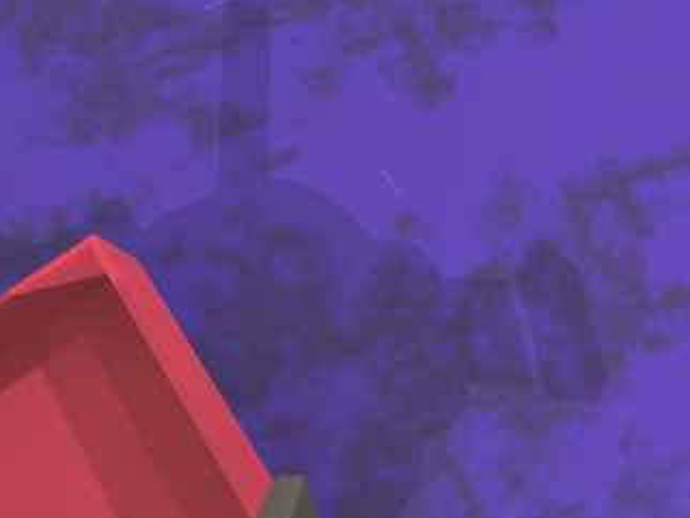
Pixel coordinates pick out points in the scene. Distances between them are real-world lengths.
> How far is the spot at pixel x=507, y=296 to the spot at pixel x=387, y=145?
The distance from the spot at pixel x=507, y=296 to the spot at pixel x=387, y=145 is 0.066 metres.
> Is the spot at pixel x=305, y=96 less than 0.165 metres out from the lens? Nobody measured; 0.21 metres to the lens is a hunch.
nope
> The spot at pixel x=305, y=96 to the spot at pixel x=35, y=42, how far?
The Euclidean distance from the spot at pixel x=305, y=96 to the spot at pixel x=35, y=42 measures 0.109 metres.
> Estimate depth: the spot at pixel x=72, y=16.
The scene depth at the spot at pixel x=72, y=16 is 0.267 metres.
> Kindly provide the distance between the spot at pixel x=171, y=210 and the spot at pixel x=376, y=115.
Measured in 3D, the distance from the spot at pixel x=171, y=210 to the spot at pixel x=376, y=115 is 0.073 metres.
